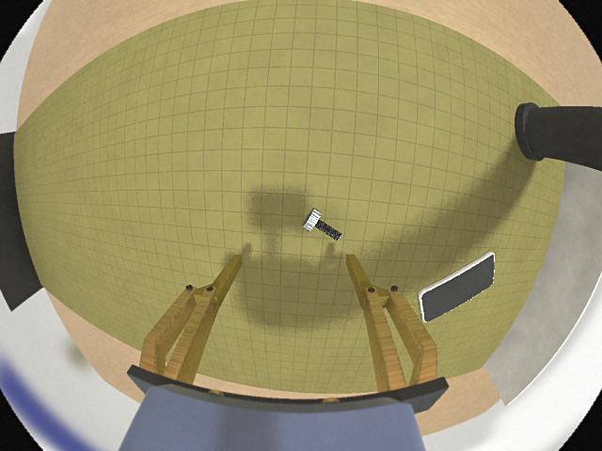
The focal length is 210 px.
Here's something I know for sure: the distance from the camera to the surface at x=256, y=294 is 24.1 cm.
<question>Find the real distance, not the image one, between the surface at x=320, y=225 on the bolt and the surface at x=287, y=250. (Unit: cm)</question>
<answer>4.9 cm.</answer>
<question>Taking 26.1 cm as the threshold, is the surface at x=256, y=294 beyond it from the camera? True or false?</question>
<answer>False.</answer>
